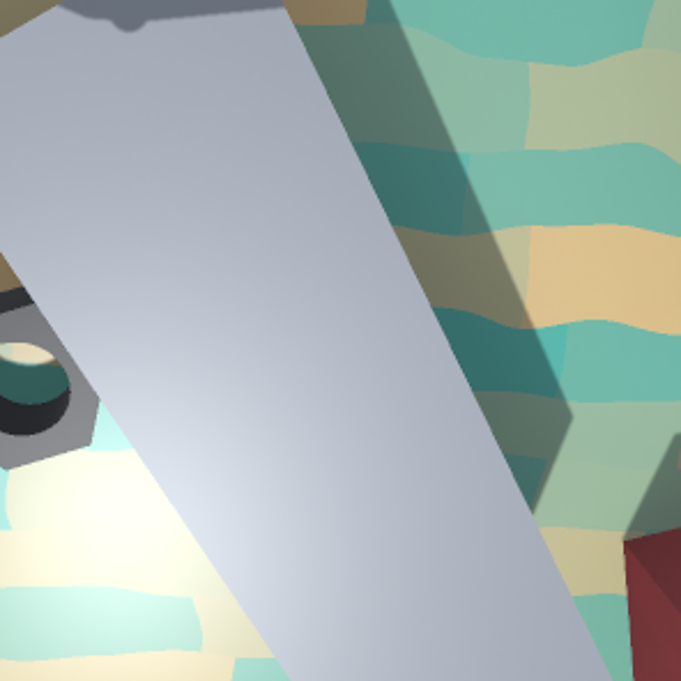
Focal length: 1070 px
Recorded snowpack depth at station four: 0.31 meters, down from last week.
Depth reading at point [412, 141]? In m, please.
I'd say 0.228 meters.

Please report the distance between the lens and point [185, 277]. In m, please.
The camera is 0.166 meters from point [185, 277].

